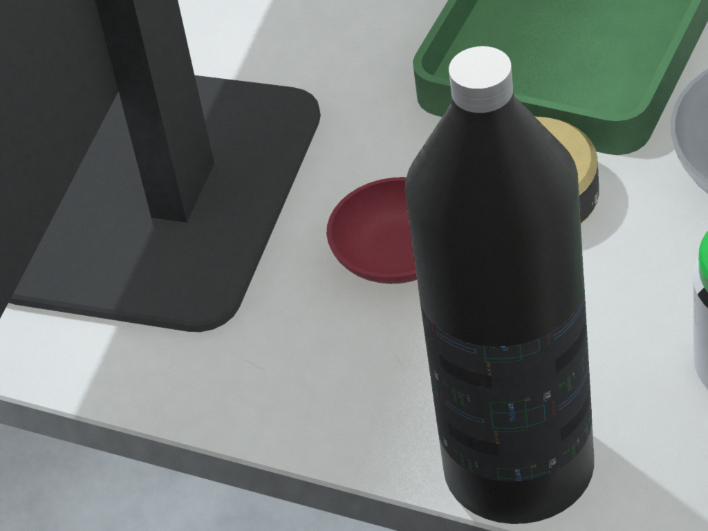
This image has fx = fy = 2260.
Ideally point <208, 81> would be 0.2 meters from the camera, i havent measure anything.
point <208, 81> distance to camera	1.55 meters
